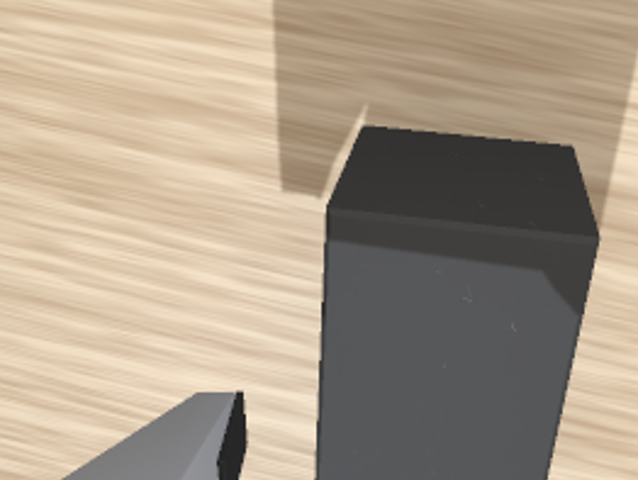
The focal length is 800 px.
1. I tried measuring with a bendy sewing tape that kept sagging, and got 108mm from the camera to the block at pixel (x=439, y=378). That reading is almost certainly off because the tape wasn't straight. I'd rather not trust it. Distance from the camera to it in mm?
Roughly 124mm
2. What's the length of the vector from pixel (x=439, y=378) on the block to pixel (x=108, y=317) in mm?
Roughly 88mm
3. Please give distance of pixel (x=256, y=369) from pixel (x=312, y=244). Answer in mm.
Roughly 35mm
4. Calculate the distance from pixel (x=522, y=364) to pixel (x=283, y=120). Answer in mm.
Roughly 66mm
